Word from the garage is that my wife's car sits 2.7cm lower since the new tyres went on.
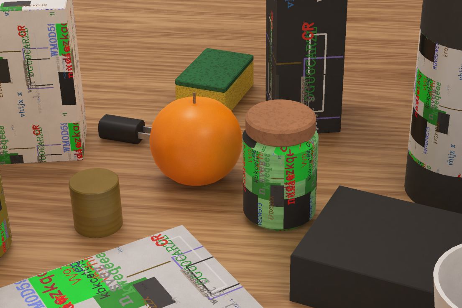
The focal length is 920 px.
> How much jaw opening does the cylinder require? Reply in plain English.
It measures about 4cm.
